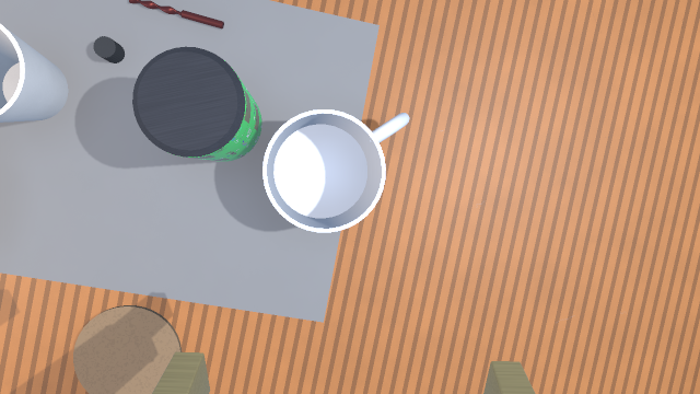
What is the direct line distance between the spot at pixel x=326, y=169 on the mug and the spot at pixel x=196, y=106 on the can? about 14.9 centimetres
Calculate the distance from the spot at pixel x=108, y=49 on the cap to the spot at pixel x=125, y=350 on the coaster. about 25 centimetres
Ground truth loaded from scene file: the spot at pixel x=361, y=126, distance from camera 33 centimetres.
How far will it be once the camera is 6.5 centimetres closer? 26.5 centimetres
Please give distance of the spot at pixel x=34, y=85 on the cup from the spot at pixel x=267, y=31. about 17.9 centimetres
